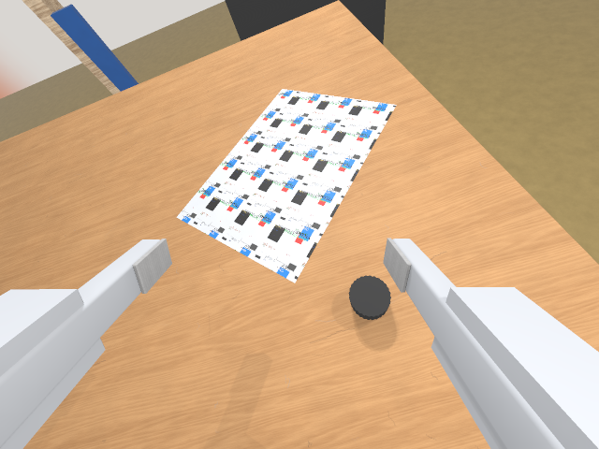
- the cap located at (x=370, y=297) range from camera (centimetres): 21
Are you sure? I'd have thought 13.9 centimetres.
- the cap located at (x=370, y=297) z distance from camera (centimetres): 21
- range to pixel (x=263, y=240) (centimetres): 29.2
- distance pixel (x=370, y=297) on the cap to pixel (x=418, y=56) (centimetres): 218.2
